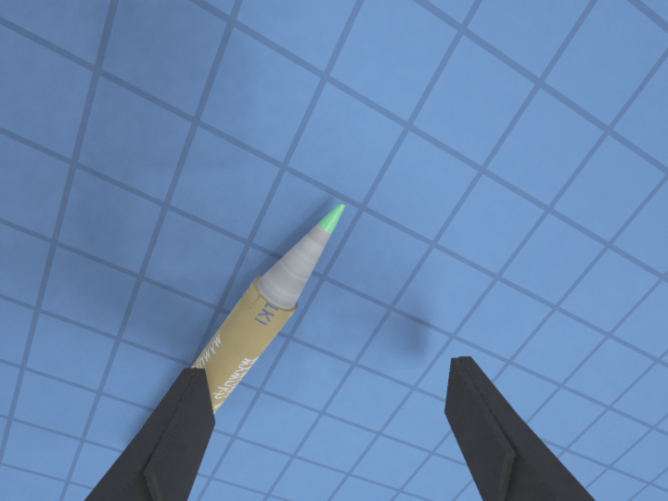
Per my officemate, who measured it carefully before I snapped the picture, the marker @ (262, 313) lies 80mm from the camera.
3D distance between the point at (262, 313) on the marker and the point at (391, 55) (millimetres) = 68
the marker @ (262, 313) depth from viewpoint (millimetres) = 80
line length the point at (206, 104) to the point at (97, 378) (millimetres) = 90
